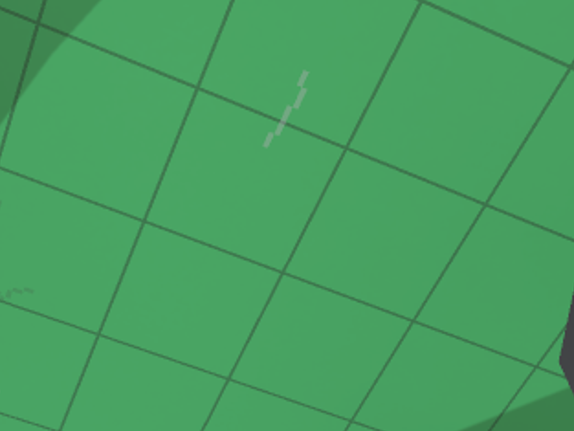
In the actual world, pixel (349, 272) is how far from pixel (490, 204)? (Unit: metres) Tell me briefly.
The distance from pixel (349, 272) to pixel (490, 204) is 0.018 m.

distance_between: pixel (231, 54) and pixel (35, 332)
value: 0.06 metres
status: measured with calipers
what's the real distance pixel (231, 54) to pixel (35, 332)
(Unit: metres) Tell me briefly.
The Euclidean distance from pixel (231, 54) to pixel (35, 332) measures 0.06 m.

